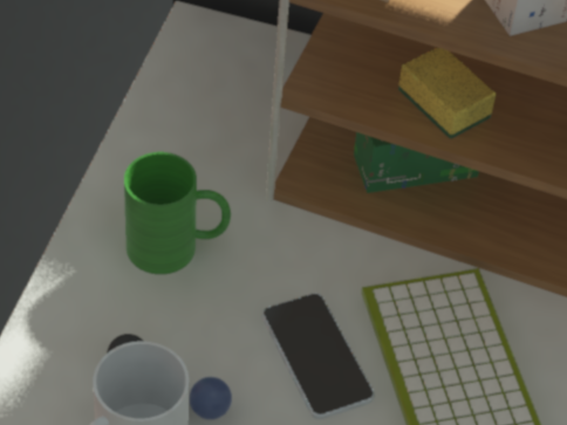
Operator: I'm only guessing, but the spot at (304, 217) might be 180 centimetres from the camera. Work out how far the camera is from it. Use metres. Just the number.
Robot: 1.81
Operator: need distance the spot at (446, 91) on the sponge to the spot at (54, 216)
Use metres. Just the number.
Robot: 1.27
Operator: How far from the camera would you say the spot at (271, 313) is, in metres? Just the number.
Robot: 1.71
